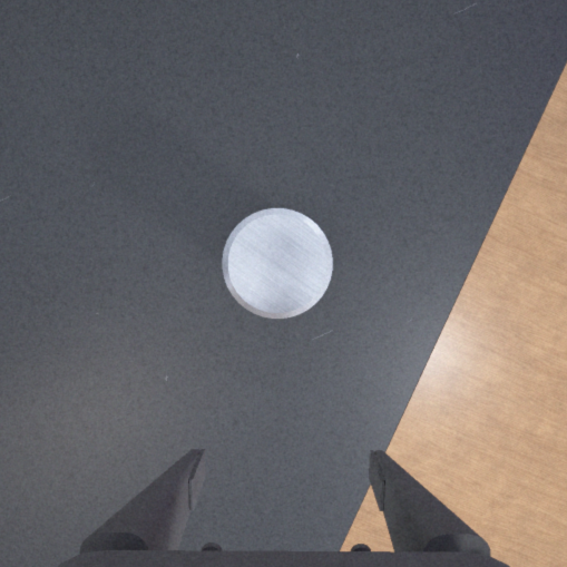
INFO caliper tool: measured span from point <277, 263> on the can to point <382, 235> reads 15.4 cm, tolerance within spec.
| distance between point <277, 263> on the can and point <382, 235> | 15.4 cm |
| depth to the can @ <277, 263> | 23.7 cm |
